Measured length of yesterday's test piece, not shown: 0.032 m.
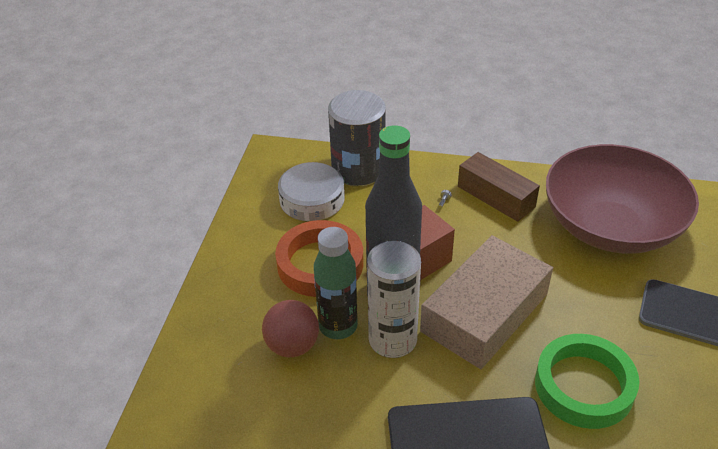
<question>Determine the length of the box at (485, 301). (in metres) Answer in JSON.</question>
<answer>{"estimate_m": 0.145}</answer>
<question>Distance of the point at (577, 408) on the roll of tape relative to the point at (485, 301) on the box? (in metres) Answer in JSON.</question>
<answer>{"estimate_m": 0.146}</answer>
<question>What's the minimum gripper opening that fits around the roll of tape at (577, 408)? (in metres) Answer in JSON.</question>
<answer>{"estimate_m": 0.098}</answer>
